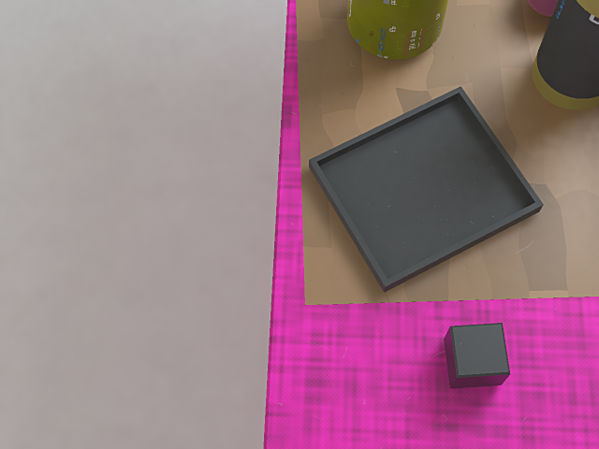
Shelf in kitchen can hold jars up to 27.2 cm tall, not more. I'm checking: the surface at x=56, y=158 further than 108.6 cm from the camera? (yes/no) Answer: yes
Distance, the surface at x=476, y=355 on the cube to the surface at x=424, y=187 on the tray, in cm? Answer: roughly 12.2 cm
